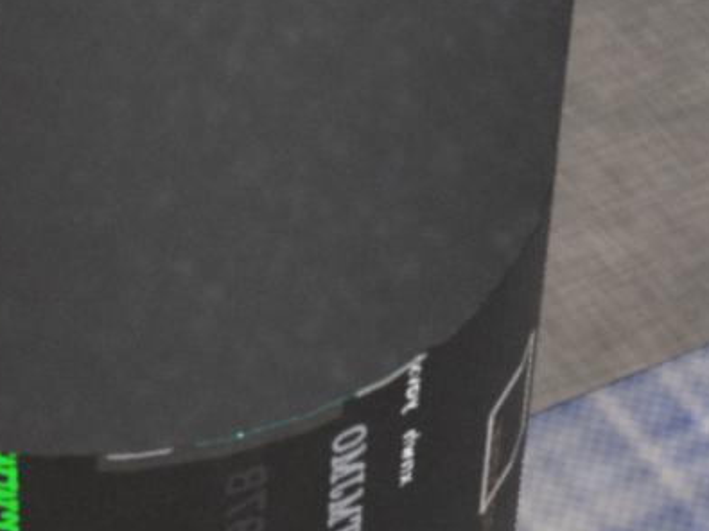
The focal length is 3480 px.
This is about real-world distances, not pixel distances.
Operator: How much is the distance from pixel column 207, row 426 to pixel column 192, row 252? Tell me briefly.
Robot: Straight line: 20 millimetres.
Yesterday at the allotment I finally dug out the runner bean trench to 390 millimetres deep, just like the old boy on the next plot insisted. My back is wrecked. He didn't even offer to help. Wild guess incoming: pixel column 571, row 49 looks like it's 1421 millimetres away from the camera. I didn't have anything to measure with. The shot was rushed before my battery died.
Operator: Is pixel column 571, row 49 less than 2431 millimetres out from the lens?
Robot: Yes
